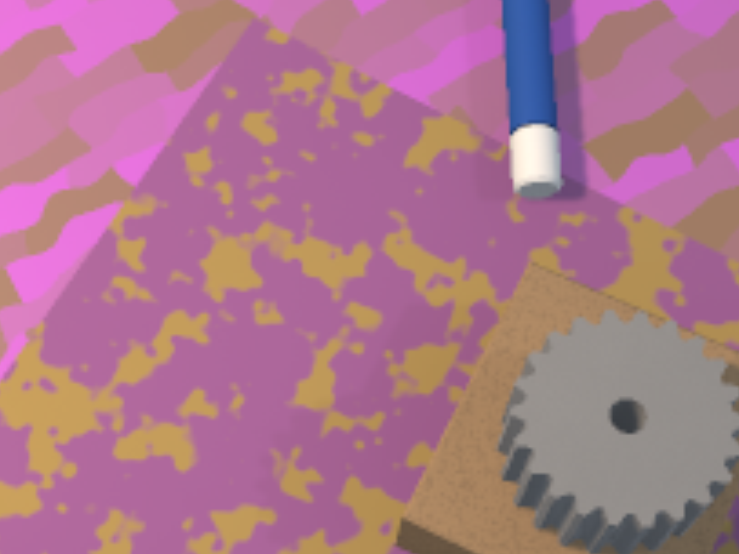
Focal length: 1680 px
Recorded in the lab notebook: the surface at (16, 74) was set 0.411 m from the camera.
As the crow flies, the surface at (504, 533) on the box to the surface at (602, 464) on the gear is 0.029 m.
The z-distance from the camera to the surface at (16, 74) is 0.411 m.
